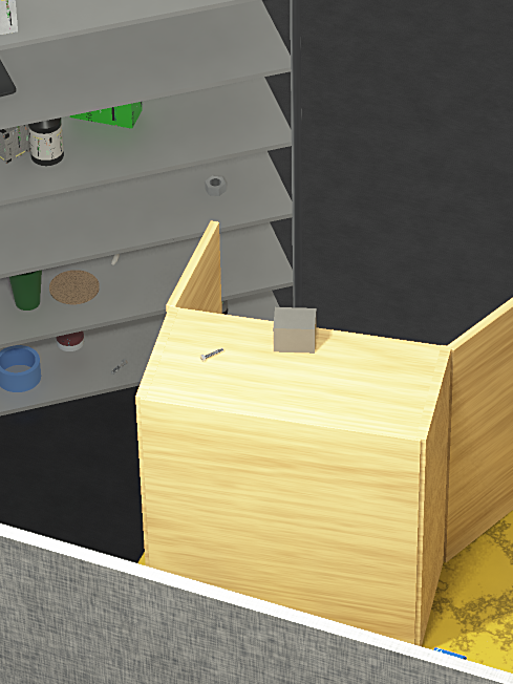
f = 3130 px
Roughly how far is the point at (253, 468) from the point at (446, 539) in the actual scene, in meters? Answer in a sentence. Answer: They're about 0.45 metres apart.
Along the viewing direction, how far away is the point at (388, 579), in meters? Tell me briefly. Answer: Estimated at 4.78 metres.
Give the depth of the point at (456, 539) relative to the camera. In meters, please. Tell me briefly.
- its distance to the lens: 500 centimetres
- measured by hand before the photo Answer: 5 metres, as you mentioned.
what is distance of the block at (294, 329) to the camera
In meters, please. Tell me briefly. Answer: 4.67 metres.
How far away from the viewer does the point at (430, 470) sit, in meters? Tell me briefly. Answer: Depth: 4.67 metres.
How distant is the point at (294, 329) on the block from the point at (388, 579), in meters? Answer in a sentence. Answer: I get 0.42 metres.
